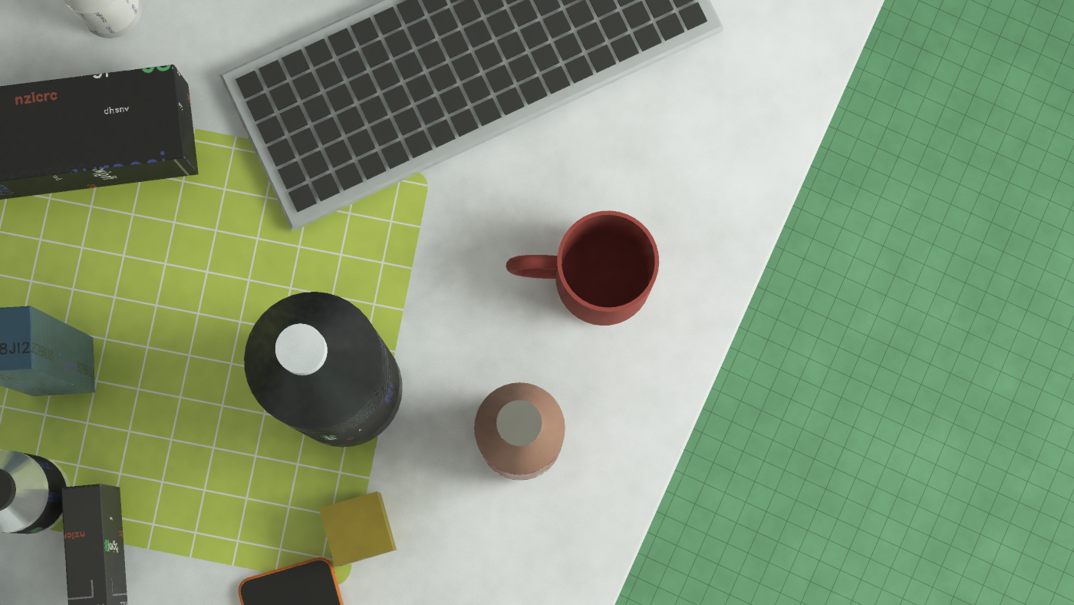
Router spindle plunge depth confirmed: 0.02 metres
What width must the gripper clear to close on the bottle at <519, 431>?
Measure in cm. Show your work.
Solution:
Distance from the camera ≈ 149.8 cm
Edge pixels: (480, 451), (561, 410)
Size in pixels = √((561 - 480)² + (451 - 410)²) = 91 px
Focal length ≈ 2200 px
Physical size = distance from the camera · size in pixels / focal length = 149.8 · 91 / 2200 = 6.2 cm
